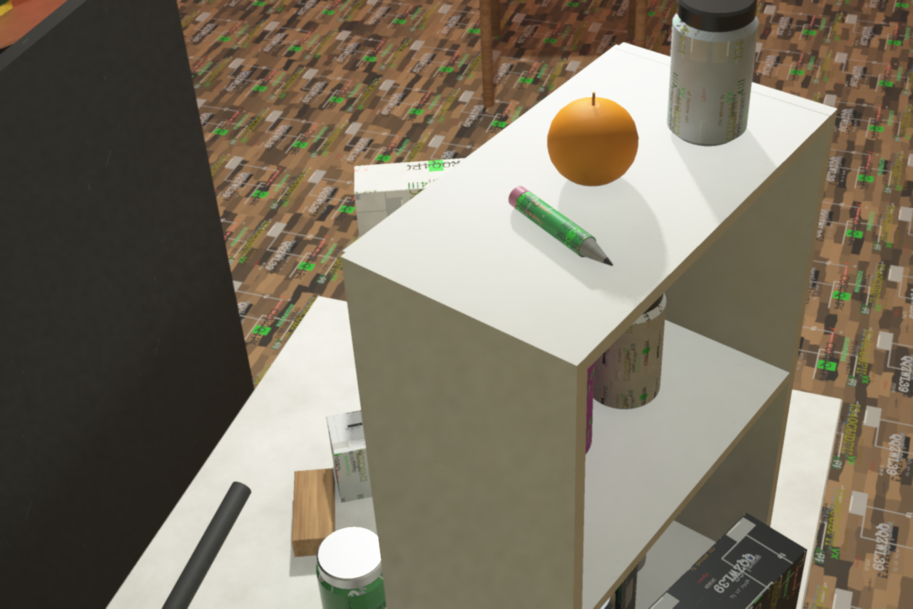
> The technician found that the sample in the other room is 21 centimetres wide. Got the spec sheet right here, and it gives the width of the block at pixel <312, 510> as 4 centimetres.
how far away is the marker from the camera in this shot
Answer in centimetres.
Around 79.1 cm.
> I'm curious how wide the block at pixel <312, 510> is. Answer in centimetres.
4 cm.
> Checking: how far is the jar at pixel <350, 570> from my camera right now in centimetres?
Around 105.7 cm.
